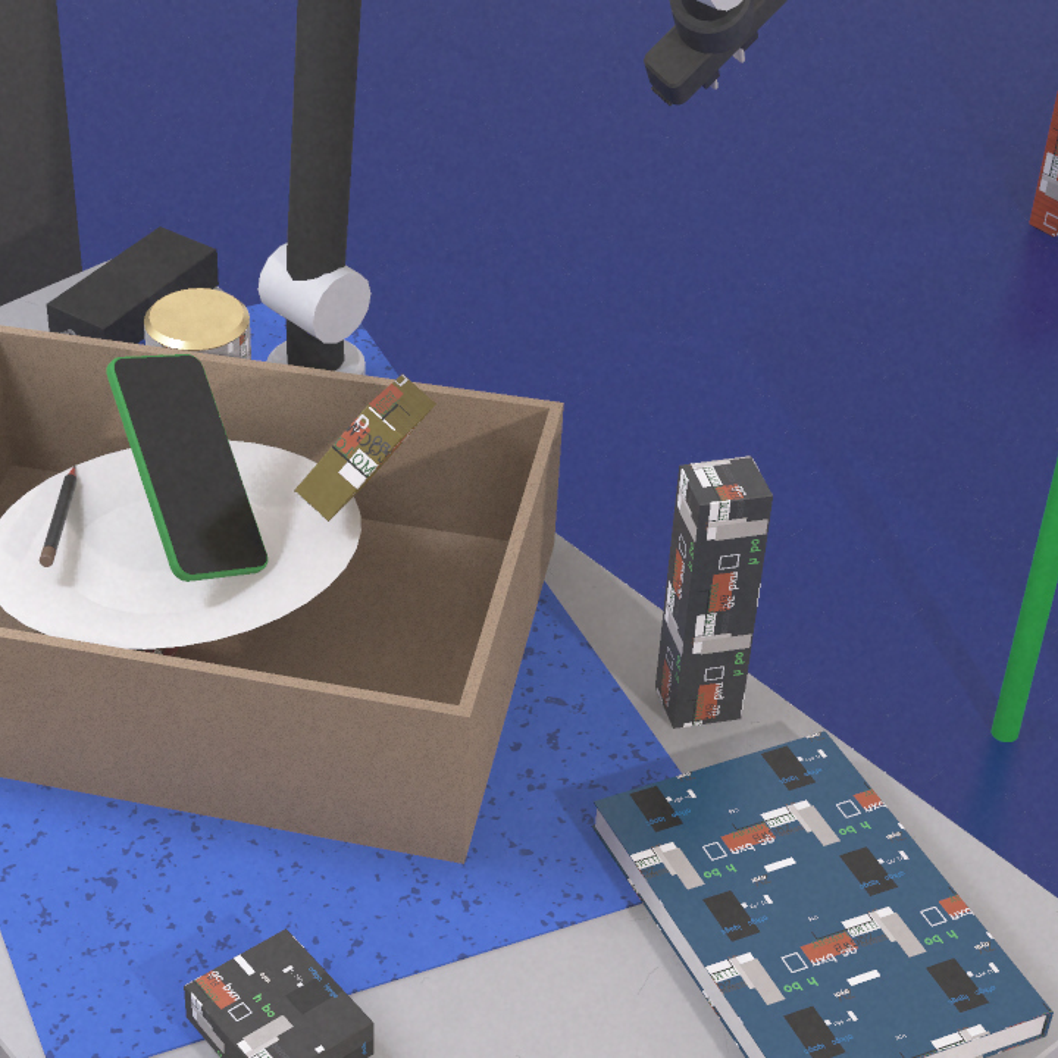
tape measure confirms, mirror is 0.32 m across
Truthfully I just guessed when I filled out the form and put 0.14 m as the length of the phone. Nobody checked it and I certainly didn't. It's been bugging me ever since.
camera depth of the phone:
1.42 m
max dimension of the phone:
0.15 m
